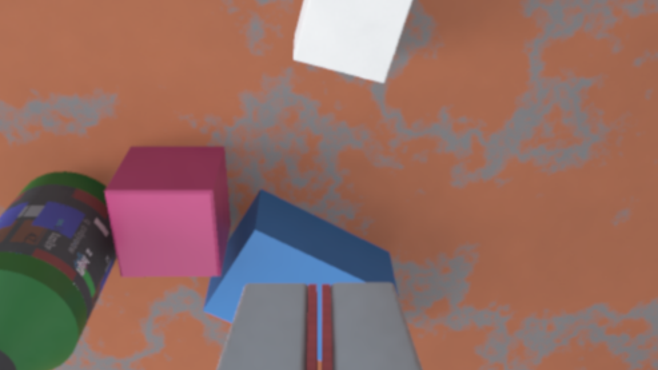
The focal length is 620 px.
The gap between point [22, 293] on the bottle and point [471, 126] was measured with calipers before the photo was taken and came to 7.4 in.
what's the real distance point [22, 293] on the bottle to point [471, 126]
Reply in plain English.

The stated value is 7.4 in.

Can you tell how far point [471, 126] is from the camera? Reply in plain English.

Depth: 10.6 in.

